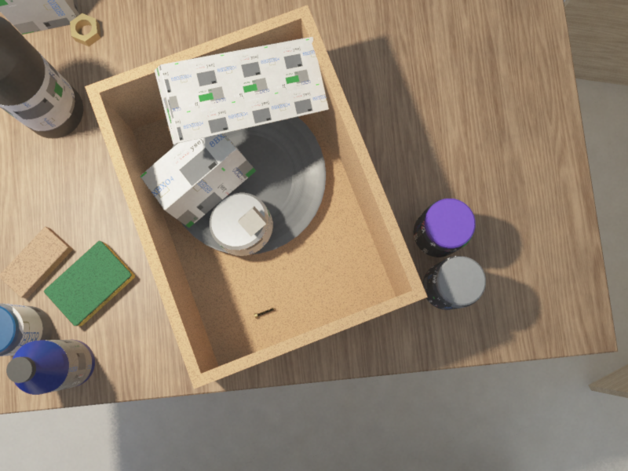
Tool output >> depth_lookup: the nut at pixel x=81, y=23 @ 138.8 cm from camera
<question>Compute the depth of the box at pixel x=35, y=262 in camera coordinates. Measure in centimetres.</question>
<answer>approximately 130.6 cm</answer>
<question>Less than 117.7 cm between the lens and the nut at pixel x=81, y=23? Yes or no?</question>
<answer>no</answer>
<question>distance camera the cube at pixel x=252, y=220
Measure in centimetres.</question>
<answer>approximately 122.3 cm</answer>
